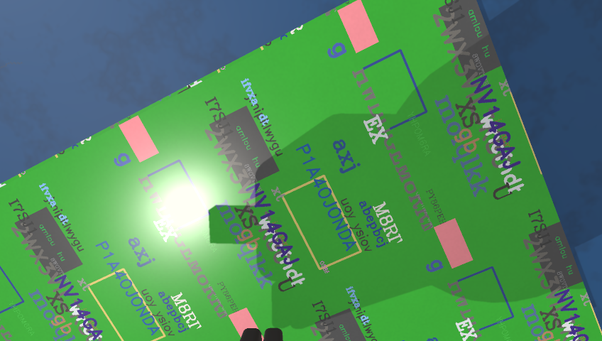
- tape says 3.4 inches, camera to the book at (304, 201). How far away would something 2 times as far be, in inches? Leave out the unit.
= 6.8
